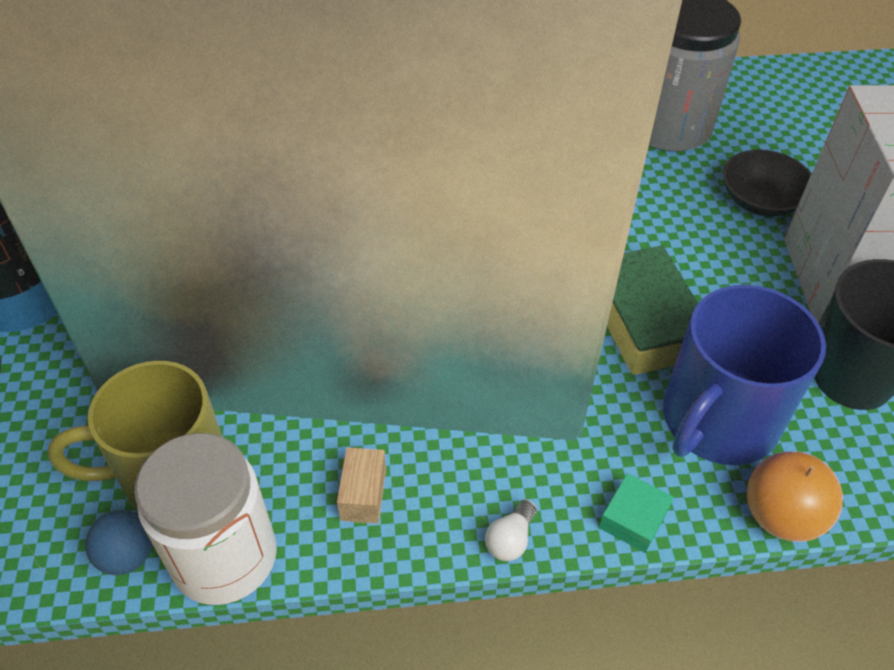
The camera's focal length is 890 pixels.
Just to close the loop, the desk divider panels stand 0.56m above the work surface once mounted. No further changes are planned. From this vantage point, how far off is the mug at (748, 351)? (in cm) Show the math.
Actual size: about 13.3 cm
Endpoints: (714, 462), (773, 290)
Size in the image = sqrt((773 - 714)^2 + (462 - 290)^2) = 182 px
Distance from the camera = focal length * actual size / size in the image = 890 * 13.3 / 182 = 65.0 cm
